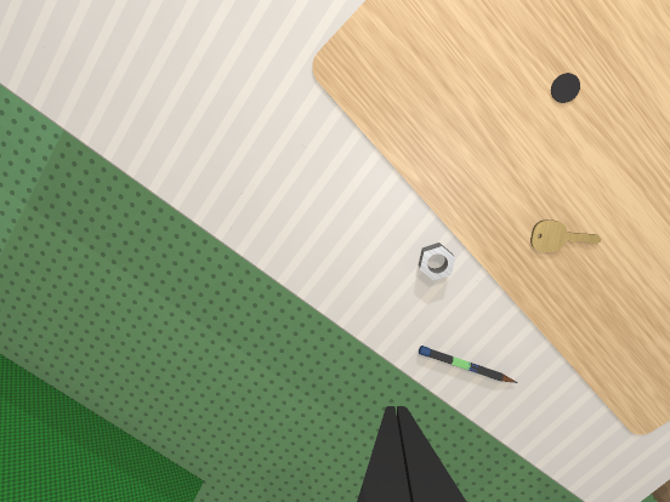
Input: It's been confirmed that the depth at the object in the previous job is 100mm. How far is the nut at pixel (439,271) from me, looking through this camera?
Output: 306mm
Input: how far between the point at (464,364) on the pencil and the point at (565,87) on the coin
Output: 232mm
